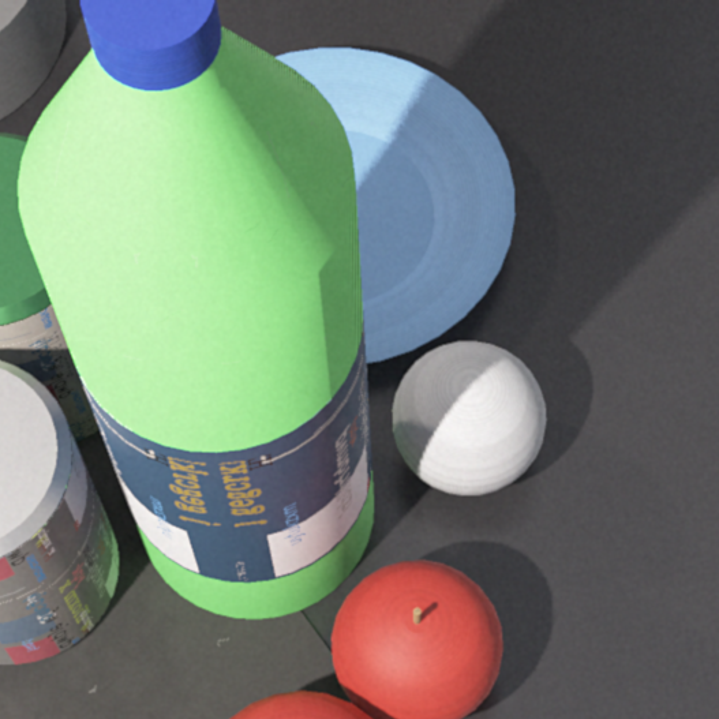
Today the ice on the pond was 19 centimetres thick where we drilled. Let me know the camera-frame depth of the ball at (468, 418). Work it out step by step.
True span ~ 5.5 cm
Edges: (393, 418), (545, 418)
Span in the image = 545 - 393 = 152 px
Focal length ~ 1900 px
Depth = focal length * true span / span in the image = 1900 * 5.5 / 152 = 68.8 cm
